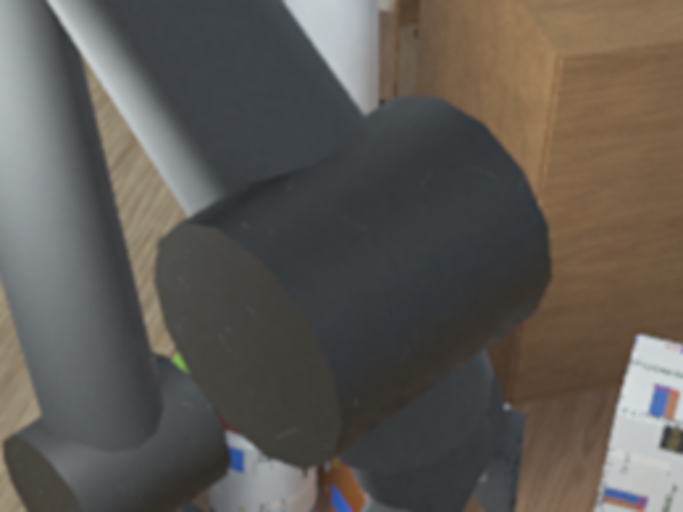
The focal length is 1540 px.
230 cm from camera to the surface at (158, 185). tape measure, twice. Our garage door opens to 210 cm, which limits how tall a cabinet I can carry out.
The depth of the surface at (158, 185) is 230 cm.
